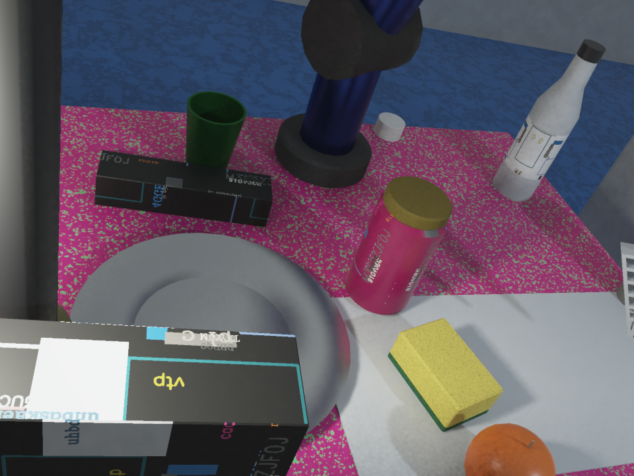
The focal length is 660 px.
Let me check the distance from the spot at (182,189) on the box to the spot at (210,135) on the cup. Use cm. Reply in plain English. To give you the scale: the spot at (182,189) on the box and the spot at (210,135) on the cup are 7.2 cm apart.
You said it's 7.2 cm.
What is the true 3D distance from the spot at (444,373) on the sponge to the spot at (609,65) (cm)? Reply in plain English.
Straight line: 337.3 cm.
